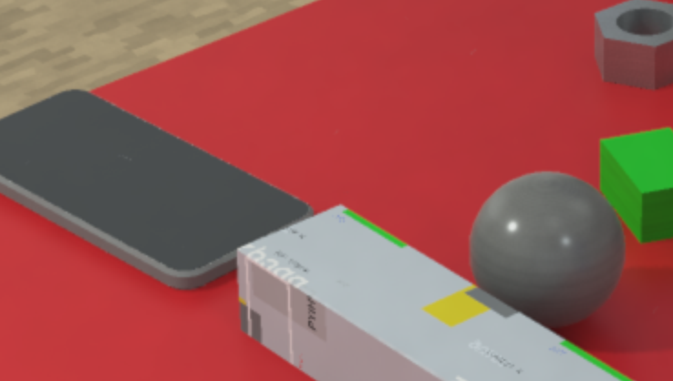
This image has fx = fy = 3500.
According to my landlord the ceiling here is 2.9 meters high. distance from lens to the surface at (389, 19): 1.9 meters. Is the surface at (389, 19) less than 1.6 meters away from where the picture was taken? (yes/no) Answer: no
